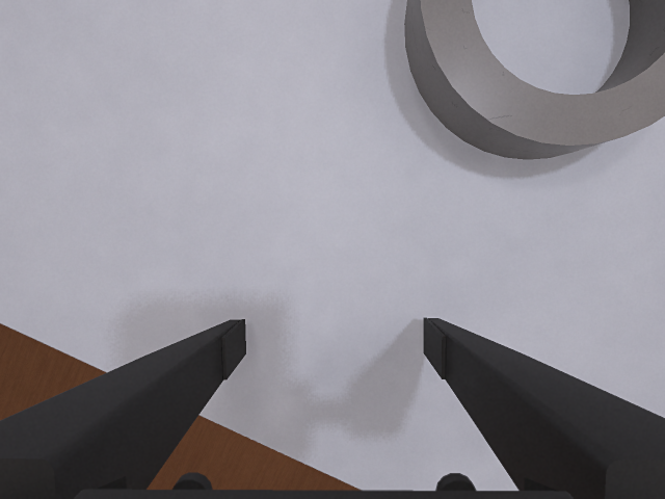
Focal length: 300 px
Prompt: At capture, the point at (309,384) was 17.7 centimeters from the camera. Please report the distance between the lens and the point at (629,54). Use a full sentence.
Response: The point at (629,54) sits 15.2 centimeters from the camera.

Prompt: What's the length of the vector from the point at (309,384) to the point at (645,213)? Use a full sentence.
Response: Measured point to point, the point at (309,384) and the point at (645,213) are 21 centimeters apart.

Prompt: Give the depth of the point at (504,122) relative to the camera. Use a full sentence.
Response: The camera sees the point at (504,122) at a depth of 13.3 centimeters.

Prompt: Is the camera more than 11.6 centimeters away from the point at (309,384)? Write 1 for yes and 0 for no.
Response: 1

